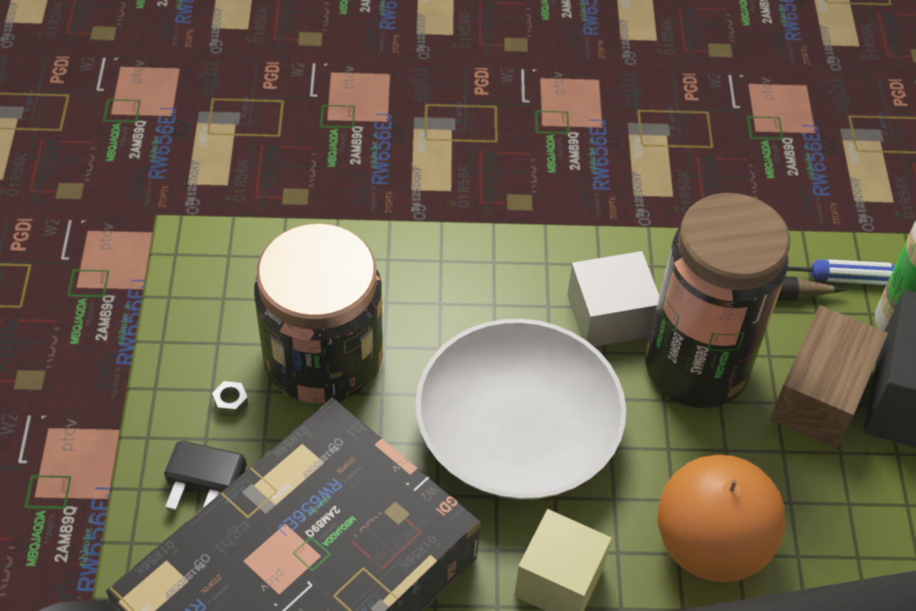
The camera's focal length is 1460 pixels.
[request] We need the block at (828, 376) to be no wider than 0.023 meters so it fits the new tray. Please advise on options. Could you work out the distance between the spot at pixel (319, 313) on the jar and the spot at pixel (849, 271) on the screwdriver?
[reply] 0.374 meters
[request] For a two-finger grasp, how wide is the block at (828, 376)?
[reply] 0.045 meters
